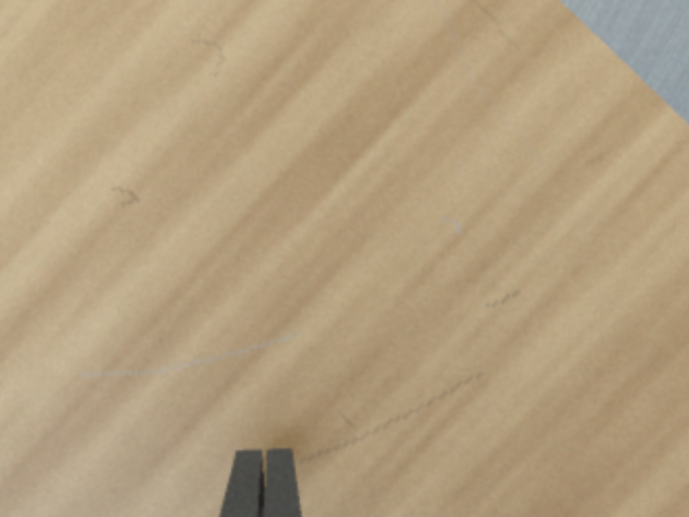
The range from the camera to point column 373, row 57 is 0.171 meters.
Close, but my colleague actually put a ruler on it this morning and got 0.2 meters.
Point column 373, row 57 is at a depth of 0.2 meters.
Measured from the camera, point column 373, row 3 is 0.2 meters away.
